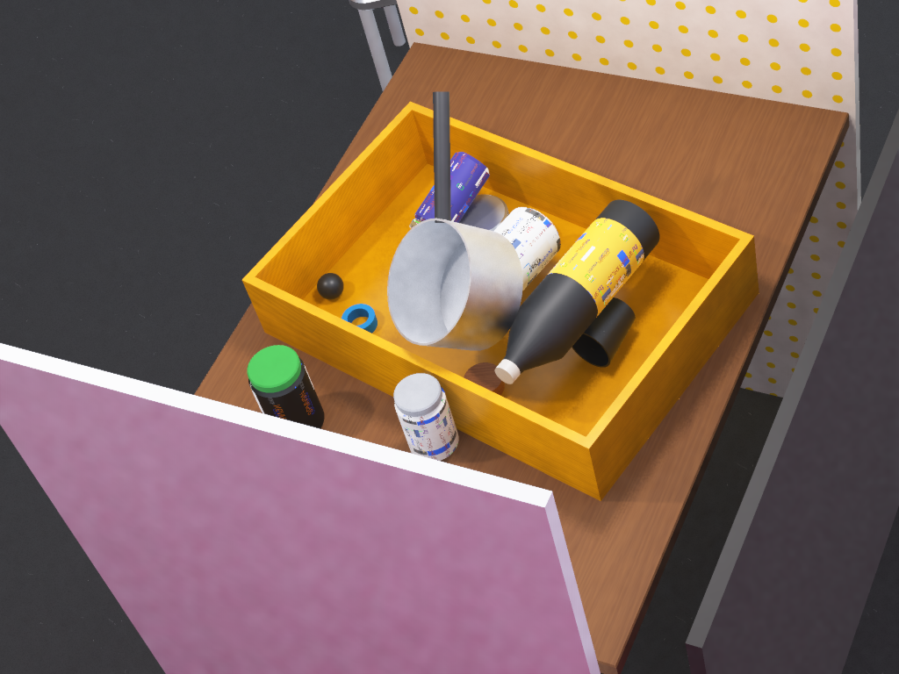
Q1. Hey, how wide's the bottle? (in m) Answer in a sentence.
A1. The span of the bottle from edge to edge is 0.08 meters.

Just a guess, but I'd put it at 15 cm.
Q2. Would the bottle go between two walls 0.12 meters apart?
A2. yes

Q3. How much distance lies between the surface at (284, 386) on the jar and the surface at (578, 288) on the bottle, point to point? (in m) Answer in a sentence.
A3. The surface at (284, 386) on the jar and the surface at (578, 288) on the bottle are 0.41 meters apart.

